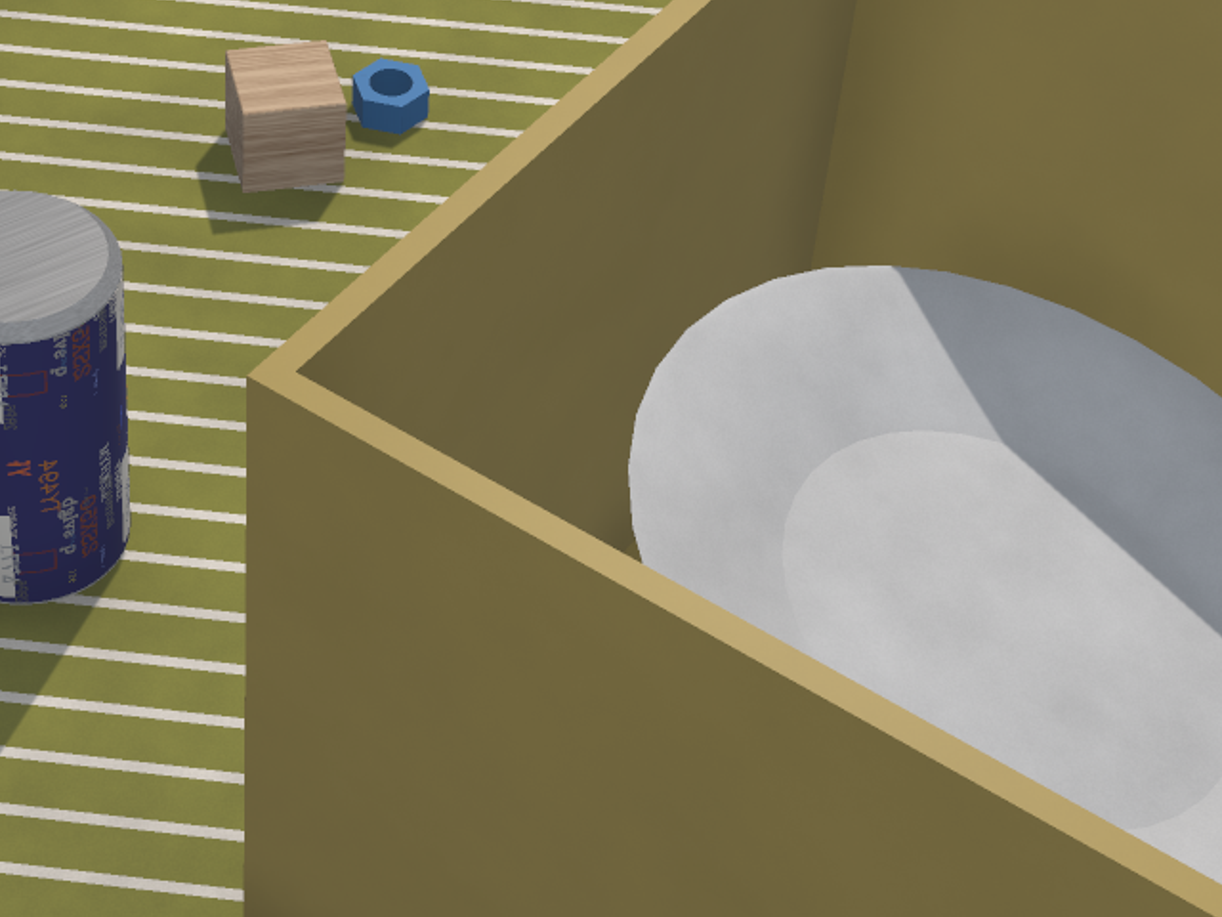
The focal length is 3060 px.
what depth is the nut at 1.138 meters
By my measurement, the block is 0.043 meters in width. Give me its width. 0.043 meters
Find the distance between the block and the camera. 1.093 meters
